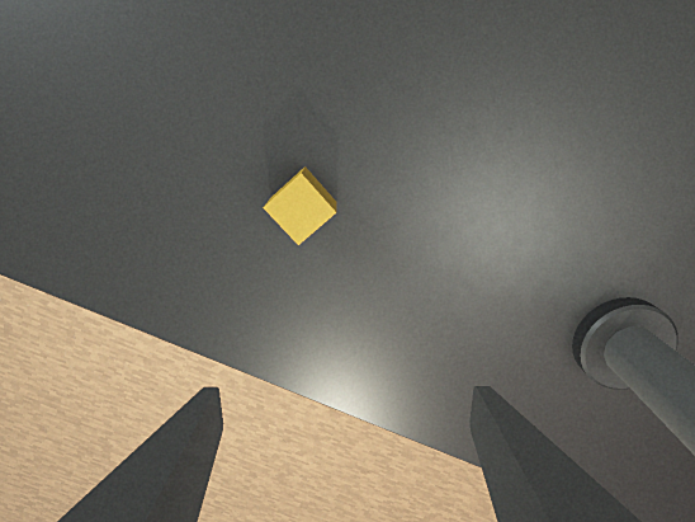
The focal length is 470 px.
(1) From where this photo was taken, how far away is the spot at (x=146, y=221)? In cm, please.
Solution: 42
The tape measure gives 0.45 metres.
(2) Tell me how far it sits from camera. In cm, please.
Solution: 45
